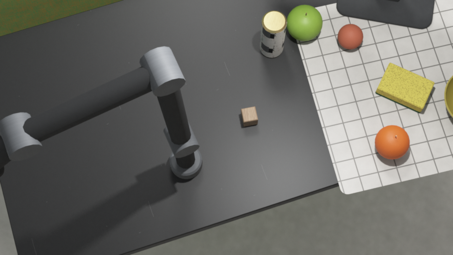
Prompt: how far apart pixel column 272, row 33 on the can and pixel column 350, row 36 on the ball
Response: Between pixel column 272, row 33 on the can and pixel column 350, row 36 on the ball, the distance is 0.19 meters.

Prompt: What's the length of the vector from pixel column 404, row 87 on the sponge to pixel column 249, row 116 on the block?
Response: The vector from pixel column 404, row 87 on the sponge to pixel column 249, row 116 on the block has a length of 0.35 meters.

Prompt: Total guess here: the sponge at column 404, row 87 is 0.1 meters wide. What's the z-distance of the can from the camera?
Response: The camera sees the can at a depth of 1.61 meters.

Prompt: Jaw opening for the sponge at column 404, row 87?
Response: In reality, the sponge at column 404, row 87 is 0.11 meters wide.

